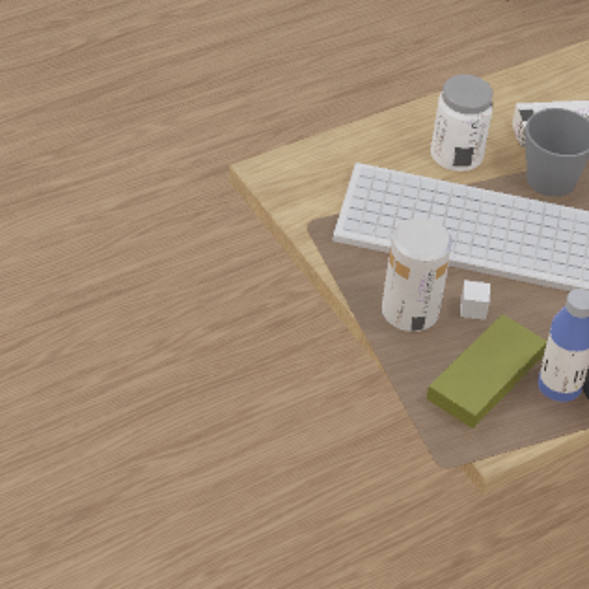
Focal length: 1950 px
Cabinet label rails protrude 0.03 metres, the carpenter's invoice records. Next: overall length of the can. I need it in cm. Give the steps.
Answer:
Distance from the camera ~ 216.5 cm
Edges: (407, 331), (425, 218)
Size in the image = sqrt((425 - 407)**2 + (331 - 218)**2) = 114 px
True size = distance from the camera * size in the image / focal length = 216.5 * 114 / 1950 = 12.7 cm
